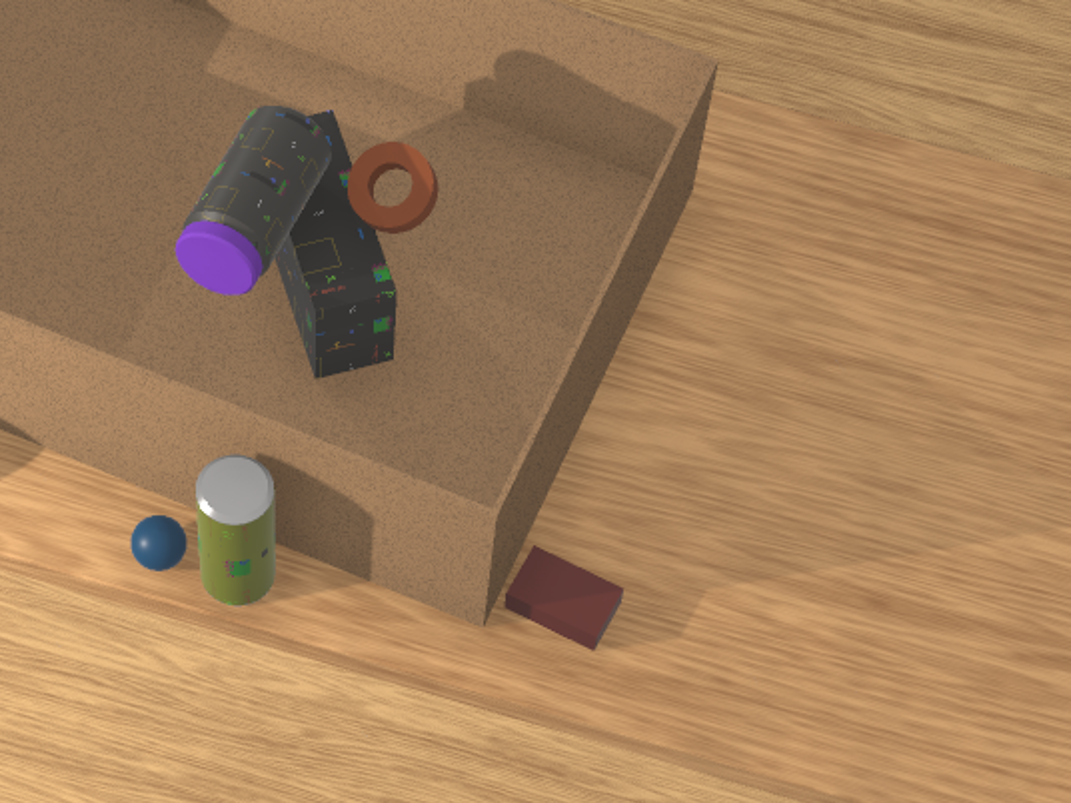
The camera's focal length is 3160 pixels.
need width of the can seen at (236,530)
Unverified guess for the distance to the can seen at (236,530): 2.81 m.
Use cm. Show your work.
Distance from the camera ≈ 213.3 cm
Endpoints: (198, 530), (274, 530)
Apparent size = 274 − 198 = 76 px
Actual size = distance from the camera × apparent size / focal length = 213.3 × 76 / 3160 = 5.1 cm
